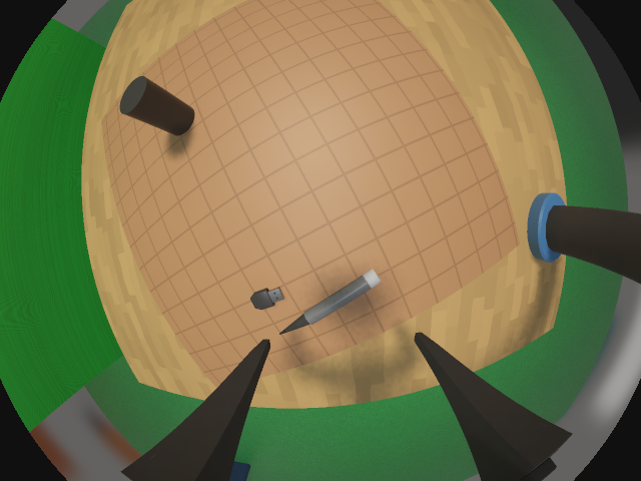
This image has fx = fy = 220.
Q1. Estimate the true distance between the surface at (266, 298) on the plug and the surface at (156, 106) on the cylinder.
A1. ~8.1 in

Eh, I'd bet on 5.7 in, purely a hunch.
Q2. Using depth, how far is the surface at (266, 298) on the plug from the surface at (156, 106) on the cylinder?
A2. ~8.1 in

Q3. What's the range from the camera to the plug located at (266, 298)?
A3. ~7.7 in

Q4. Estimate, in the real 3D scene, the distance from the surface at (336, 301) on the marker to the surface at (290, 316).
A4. ~2 in

